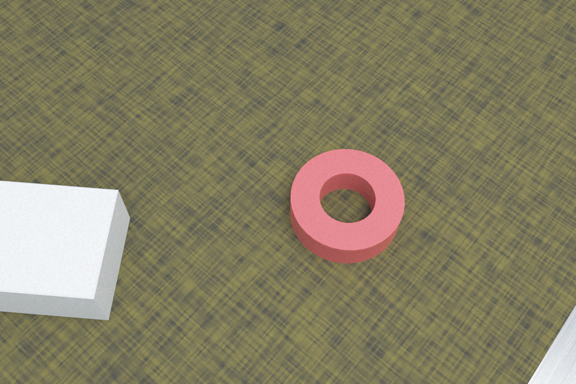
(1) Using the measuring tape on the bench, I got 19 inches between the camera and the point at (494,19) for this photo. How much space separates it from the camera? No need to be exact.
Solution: Depth: 19 inches.
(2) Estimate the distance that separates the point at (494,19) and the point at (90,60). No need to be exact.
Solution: I get 11 inches.
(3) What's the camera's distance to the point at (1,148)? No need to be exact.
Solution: The depth is 17 inches.
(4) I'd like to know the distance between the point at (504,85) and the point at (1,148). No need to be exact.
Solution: Straight line: 13 inches.
